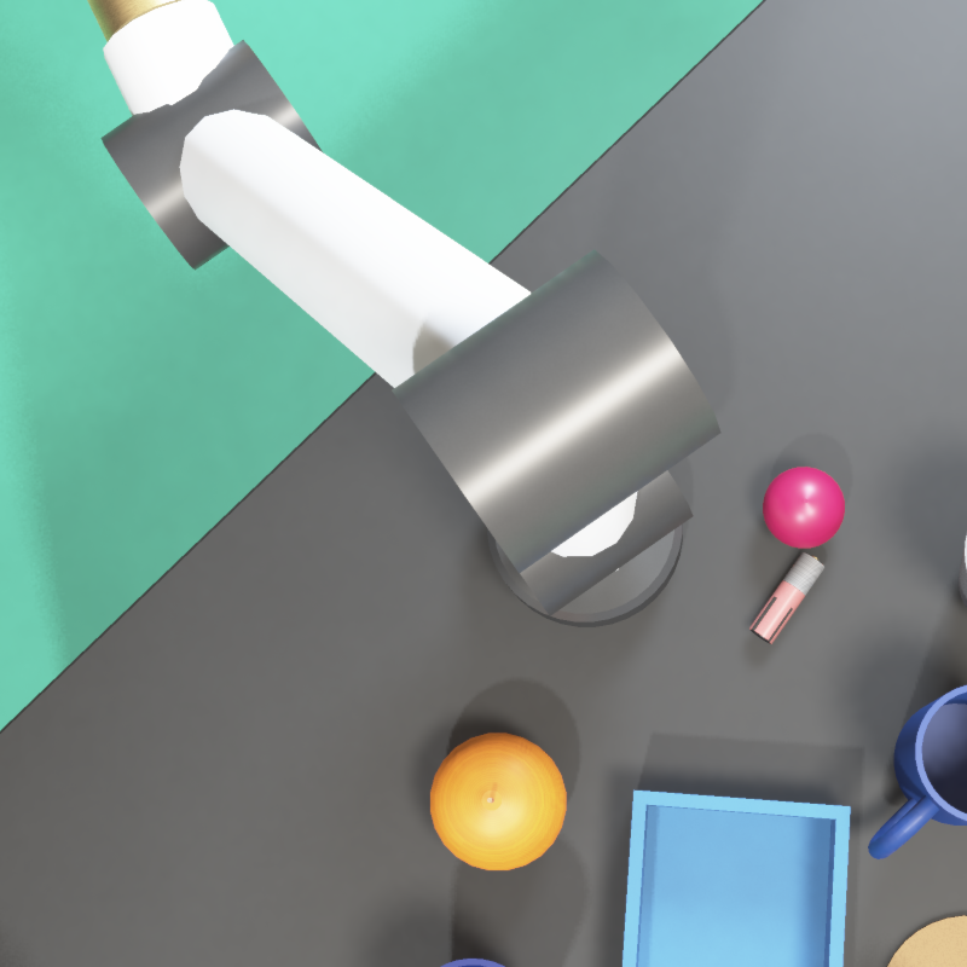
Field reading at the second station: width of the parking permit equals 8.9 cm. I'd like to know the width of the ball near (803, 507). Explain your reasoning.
Distance: about 104.9 cm
Opposite edges: (763, 507), (844, 507)
Apparent span = 844 - 763 = 81 px
Focal length: about 2030 px
Physical span = distance * apparent span / focal length = 104.9 * 81 / 2030 = 4.2 cm
